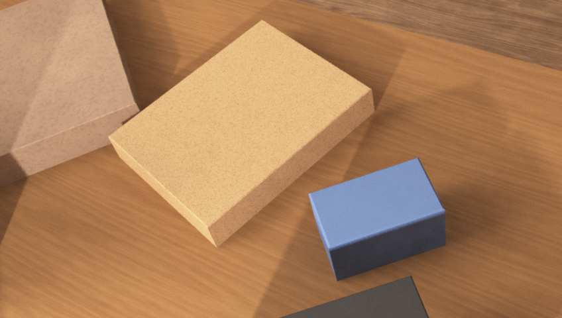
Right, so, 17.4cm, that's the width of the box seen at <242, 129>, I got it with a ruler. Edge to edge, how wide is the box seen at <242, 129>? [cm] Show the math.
True span ~ 17.4 cm (from the question)
Answer: 17.4 cm
